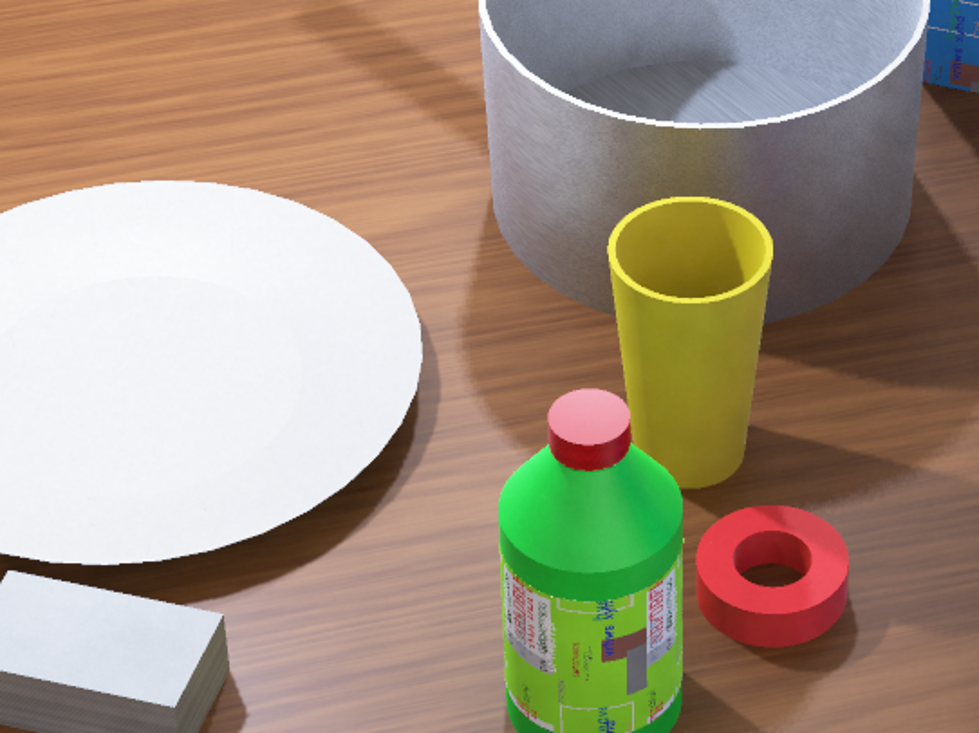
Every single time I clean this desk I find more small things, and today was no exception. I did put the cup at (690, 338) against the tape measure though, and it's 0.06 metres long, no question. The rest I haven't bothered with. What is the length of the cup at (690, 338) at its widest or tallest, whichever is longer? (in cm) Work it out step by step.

Physical size: about 6.0 cm (your figure)
There's nothing to calculate: the length is 6.0 cm.
